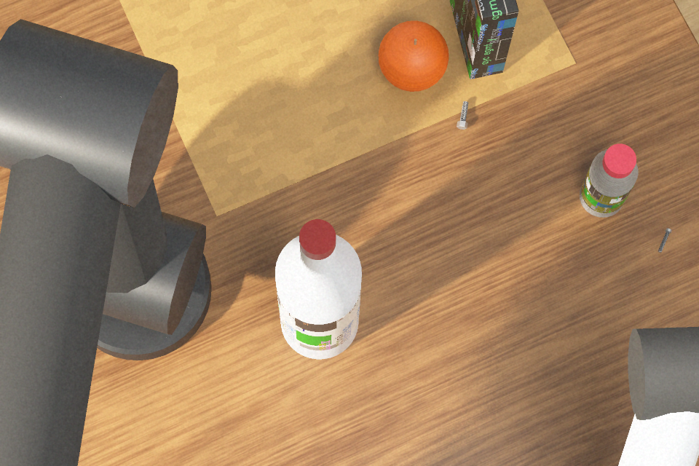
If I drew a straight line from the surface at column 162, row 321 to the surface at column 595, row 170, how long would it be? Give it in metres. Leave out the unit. 0.44
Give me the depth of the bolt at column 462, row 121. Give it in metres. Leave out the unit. 1.77
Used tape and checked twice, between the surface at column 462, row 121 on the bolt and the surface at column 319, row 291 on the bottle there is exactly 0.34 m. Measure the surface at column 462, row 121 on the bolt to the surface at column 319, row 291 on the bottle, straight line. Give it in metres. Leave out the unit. 0.34
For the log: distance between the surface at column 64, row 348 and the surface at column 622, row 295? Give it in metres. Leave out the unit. 0.68
